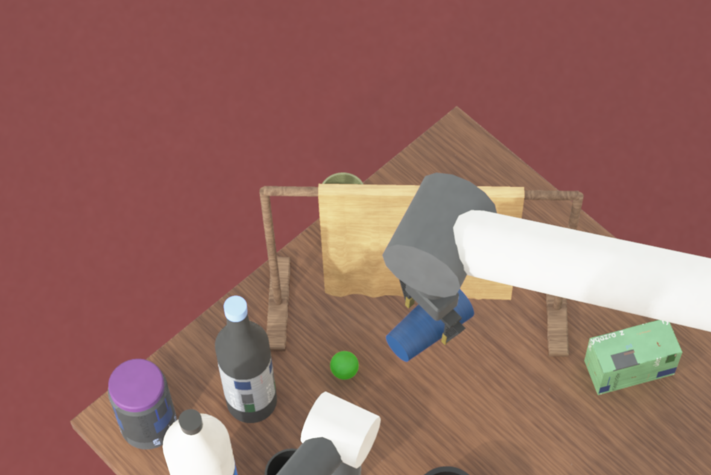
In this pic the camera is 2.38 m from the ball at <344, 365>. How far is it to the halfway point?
1.19 m.
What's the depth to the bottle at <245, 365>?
2.22 m.
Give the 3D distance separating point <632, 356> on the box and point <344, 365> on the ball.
0.42 m.
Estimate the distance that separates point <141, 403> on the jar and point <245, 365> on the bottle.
0.16 m.
